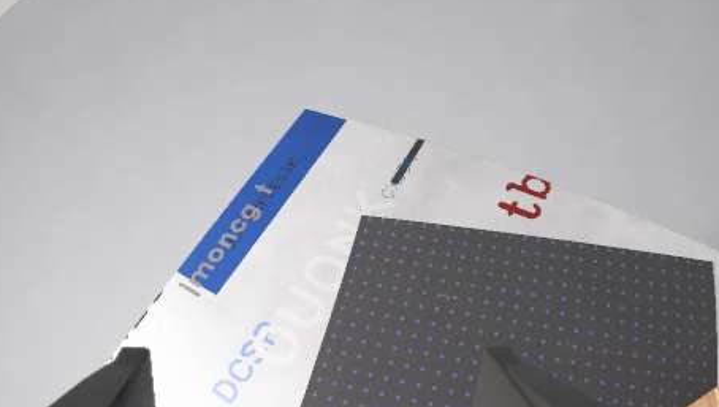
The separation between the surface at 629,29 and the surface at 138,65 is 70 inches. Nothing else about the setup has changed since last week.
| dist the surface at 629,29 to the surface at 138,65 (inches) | 70 |
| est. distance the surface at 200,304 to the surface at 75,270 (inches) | 48.5 |
